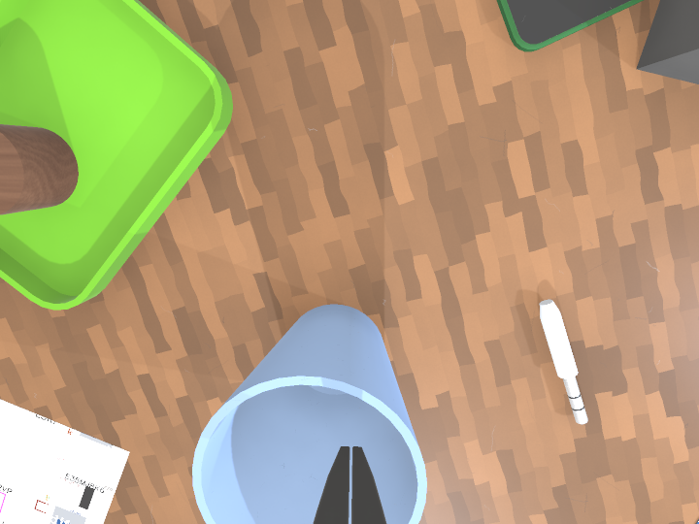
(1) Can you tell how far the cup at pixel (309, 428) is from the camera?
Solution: Relative to the camera, the cup at pixel (309, 428) sits at a depth of 9.4 inches.
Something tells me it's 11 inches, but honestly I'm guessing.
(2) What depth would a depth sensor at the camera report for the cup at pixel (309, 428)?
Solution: The range from the camera to the cup at pixel (309, 428) is 9.4 inches.
